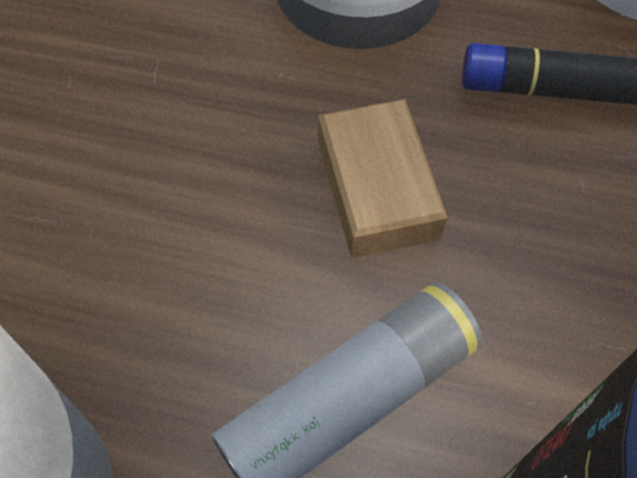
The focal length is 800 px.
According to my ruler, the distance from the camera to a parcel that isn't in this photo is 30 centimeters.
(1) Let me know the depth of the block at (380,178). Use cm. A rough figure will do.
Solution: Estimated at 23 centimeters.
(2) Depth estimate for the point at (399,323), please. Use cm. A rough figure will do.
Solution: Roughly 20 centimeters.
